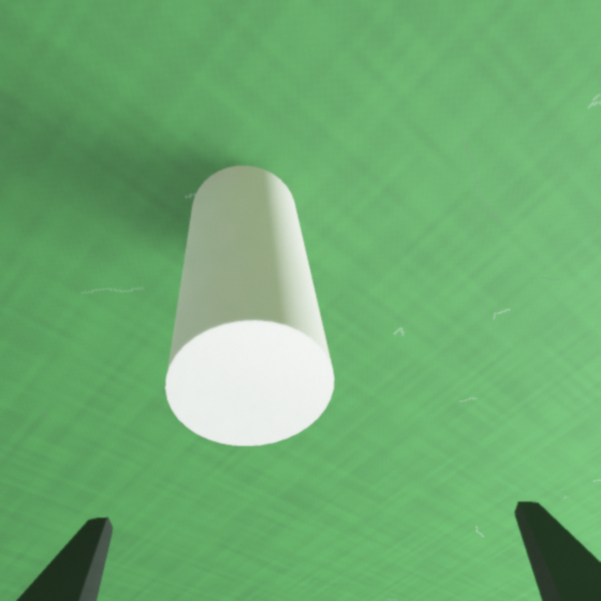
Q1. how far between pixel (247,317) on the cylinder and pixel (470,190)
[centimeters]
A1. 9 cm

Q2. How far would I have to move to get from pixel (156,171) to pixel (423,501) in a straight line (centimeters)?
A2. 17 cm

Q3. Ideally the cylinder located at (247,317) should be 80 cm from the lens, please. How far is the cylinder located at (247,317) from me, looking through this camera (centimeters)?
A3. 8 cm

